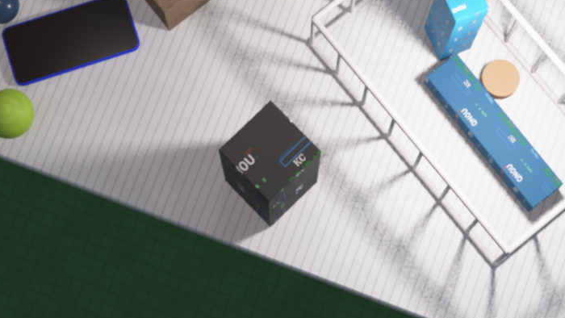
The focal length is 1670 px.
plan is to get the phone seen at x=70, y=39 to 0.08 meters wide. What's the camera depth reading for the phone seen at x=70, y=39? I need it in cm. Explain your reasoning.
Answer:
Real span ≈ 7.2 cm
Edges: (61, 9), (79, 68)
Apparent span = √((79 − 61)² + (68 − 9)²) = 62 px
Depth = focal length × real span / apparent span = 1670 × 7.2 / 62 = 193.9 cm
